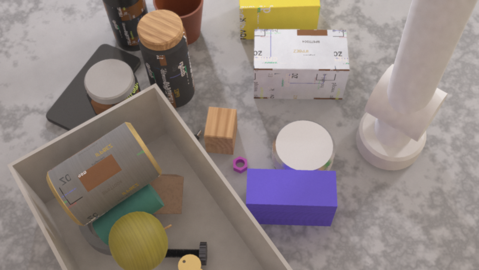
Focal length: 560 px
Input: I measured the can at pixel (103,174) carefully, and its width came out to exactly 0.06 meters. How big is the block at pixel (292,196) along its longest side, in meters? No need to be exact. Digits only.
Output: 0.09
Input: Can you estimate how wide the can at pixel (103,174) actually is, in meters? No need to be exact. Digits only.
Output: 0.06
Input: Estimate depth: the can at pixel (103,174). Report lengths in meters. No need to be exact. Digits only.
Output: 0.51
